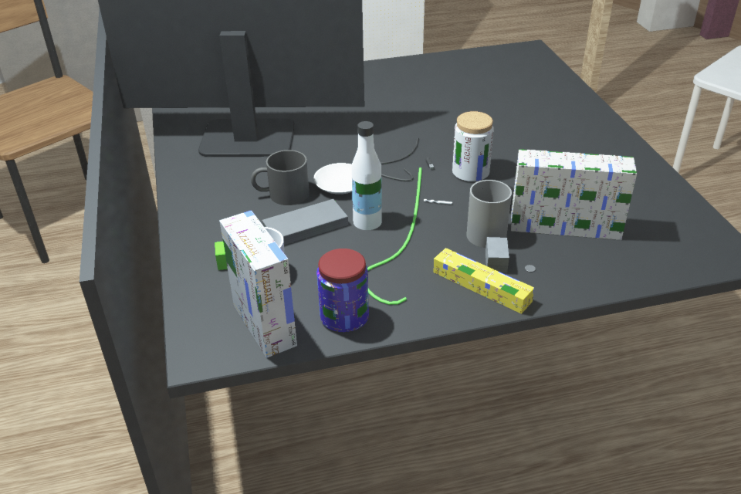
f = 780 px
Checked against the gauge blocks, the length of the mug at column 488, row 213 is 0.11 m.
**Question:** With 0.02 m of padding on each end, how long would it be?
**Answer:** 0.15 m

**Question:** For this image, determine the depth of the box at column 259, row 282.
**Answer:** approximately 0.99 m

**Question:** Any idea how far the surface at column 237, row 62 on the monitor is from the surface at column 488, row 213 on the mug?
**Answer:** approximately 0.55 m

